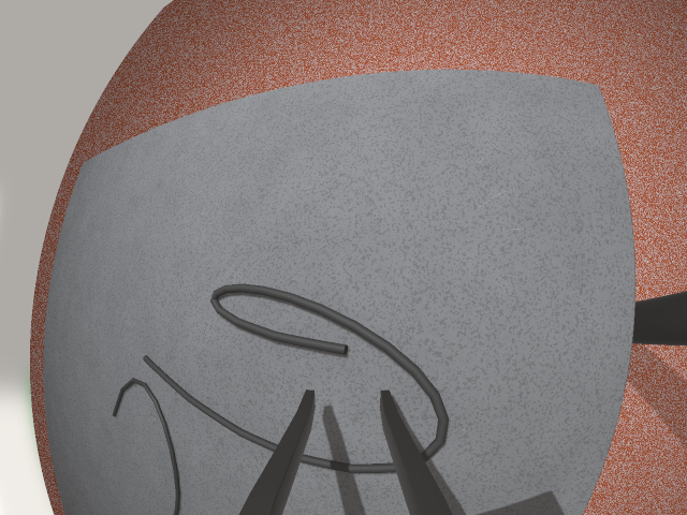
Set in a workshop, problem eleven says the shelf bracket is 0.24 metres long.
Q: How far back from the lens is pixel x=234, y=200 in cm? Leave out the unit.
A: 24.3
